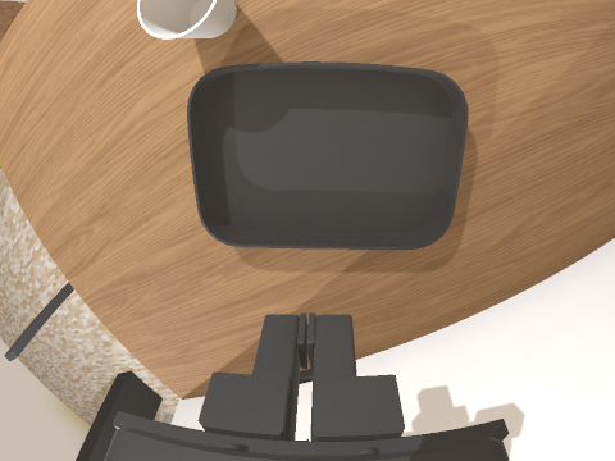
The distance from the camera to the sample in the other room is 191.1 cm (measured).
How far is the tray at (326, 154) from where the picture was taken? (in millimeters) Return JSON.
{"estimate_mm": 343}
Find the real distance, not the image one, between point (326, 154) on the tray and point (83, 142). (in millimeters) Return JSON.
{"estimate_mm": 357}
